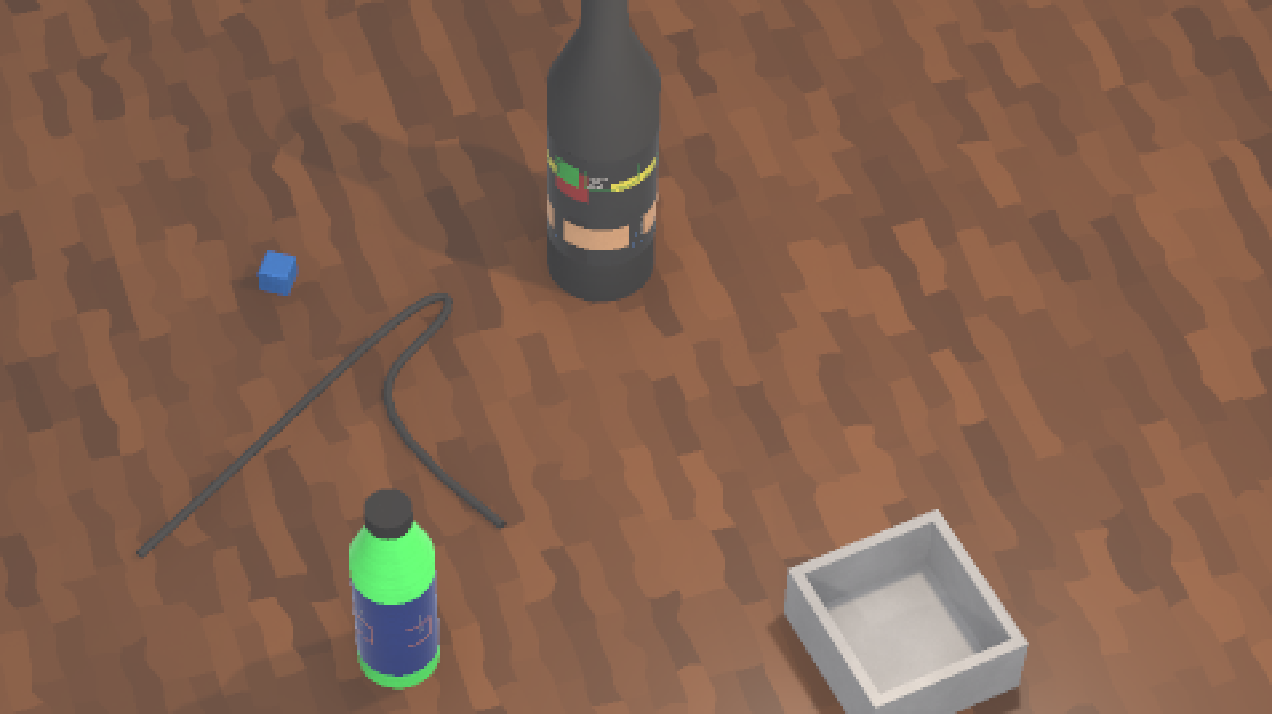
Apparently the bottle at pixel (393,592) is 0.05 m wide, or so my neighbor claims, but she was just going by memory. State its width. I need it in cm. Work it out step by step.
Distance from the camera ~ 208.6 cm
Edge pixels: (354, 590), (436, 584)
Size in pixels = sqrt((436 - 354)**2 + (590 - 584)**2) = 82 px
Focal length ~ 3320 px
Physical size = distance from the camera * size in pixels / focal length = 208.6 * 82 / 3320 = 5.2 cm
